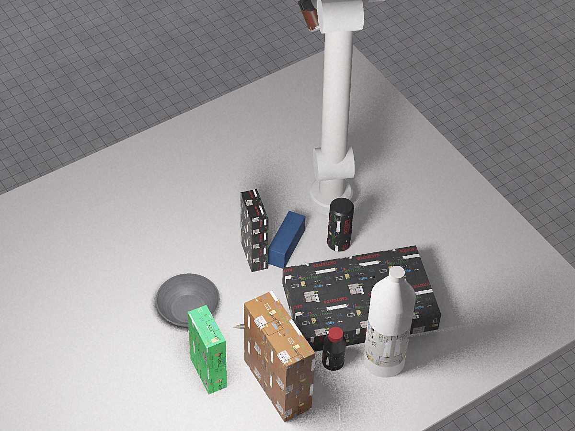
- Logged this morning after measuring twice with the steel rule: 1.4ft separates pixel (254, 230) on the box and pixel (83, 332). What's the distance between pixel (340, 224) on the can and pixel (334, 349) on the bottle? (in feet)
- 1ft
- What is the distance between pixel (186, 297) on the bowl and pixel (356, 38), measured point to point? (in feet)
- 6.4ft
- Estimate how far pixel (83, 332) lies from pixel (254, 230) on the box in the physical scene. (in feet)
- 1.4ft
